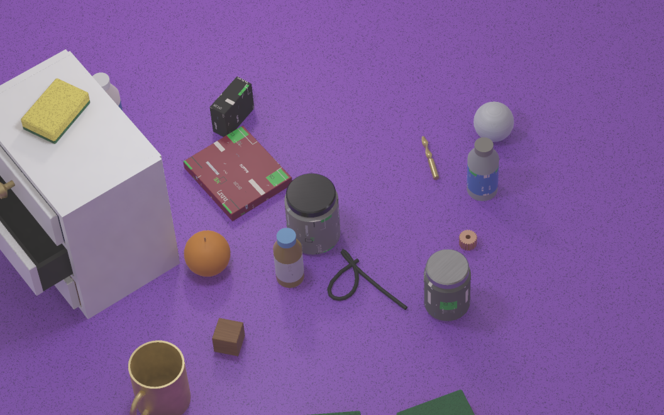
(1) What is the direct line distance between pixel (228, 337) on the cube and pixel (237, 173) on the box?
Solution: 1 ft
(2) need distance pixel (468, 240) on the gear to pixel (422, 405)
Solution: 1 ft
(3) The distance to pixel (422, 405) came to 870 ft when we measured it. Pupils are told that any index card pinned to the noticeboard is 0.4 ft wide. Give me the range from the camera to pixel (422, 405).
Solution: 870 ft can't be right. It looks like about 10 ft.
